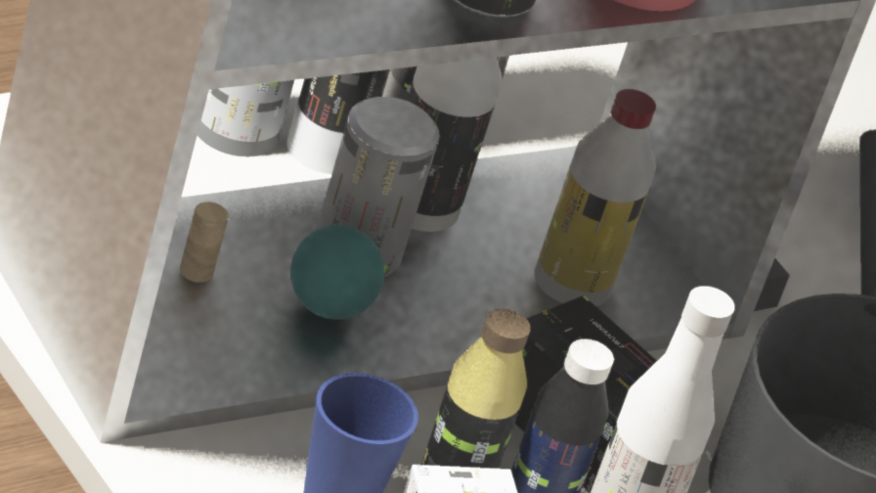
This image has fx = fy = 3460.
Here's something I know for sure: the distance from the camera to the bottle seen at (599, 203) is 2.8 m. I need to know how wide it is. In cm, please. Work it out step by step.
Depth = 280.0 cm (your figure)
Endpoints: (564, 184), (640, 211)
Apparent span = sqrt((640 - 564)^2 + (211 - 184)^2) = 81 px
Real span = depth * apparent span / focal length = 280.0 * 81 / 3460 = 6.6 cm
